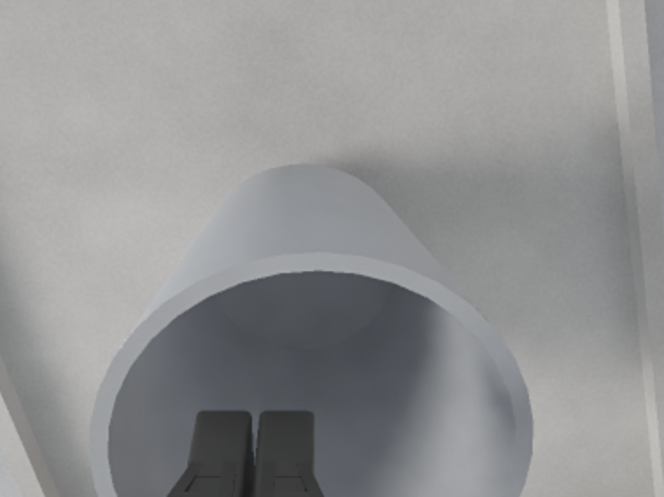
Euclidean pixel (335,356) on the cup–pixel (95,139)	7.9 centimetres
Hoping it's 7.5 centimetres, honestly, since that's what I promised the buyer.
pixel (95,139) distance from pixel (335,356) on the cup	7.9 centimetres
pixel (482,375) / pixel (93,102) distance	10.7 centimetres
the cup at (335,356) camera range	21.7 centimetres
